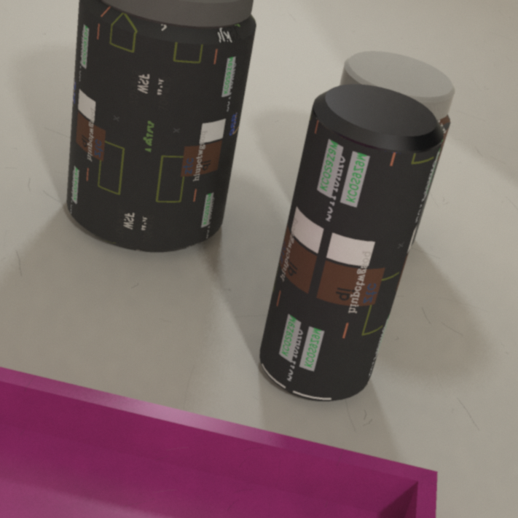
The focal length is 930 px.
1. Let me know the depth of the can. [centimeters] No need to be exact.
37 centimeters
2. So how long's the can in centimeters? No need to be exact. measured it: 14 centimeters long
14 centimeters
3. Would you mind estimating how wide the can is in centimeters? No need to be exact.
5 centimeters
